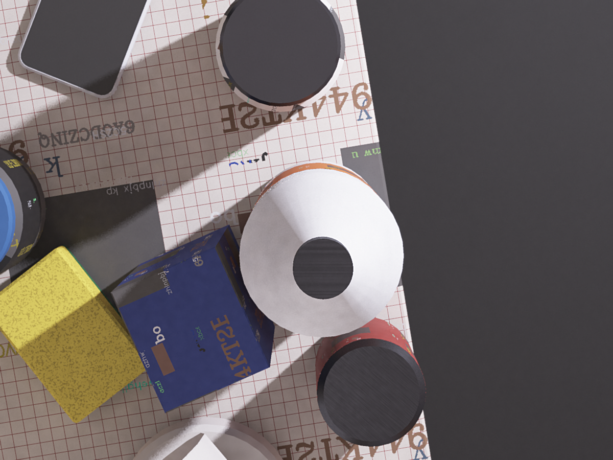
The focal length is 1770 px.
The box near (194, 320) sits 99.7 cm from the camera.
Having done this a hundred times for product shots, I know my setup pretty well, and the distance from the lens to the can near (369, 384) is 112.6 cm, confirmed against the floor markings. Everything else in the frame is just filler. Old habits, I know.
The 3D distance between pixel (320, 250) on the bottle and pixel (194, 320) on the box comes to 15.9 cm.
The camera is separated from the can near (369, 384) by 112.6 cm.
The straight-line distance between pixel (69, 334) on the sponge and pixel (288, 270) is 31.4 cm.
